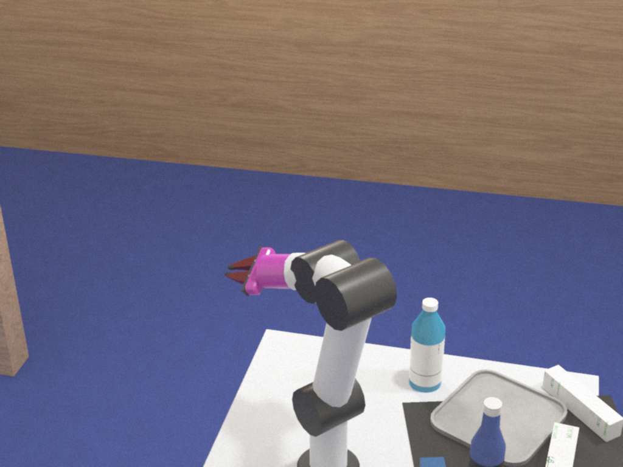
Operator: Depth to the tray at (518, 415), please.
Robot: about 2.04 m
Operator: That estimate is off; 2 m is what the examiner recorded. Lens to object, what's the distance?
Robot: 2 m
